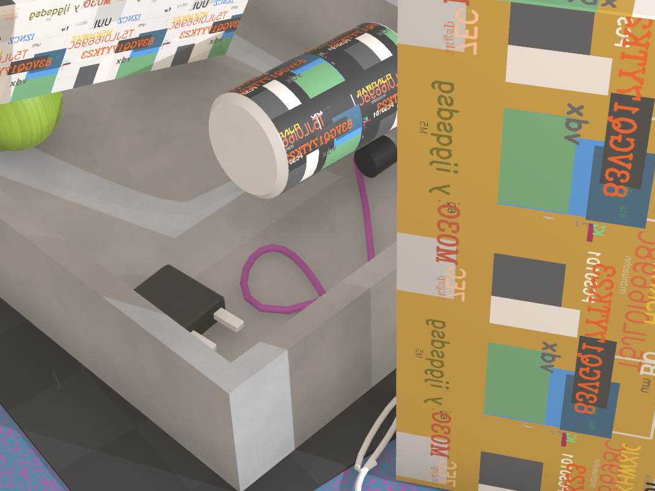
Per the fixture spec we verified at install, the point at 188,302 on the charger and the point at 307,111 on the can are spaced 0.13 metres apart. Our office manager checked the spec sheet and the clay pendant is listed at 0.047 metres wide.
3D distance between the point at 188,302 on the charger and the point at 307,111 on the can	0.13 metres.
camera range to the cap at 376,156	0.898 metres.
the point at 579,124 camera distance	0.562 metres.
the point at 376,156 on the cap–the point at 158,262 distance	0.15 metres.
